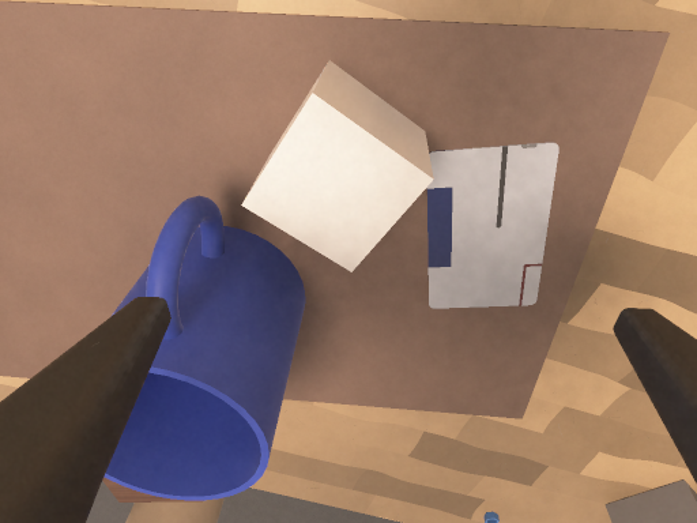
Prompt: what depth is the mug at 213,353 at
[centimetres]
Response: roughly 16.6 cm

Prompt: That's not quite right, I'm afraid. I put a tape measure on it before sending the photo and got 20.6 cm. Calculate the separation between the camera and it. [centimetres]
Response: 20.6 cm

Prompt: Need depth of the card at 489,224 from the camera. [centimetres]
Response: roughly 26.8 cm

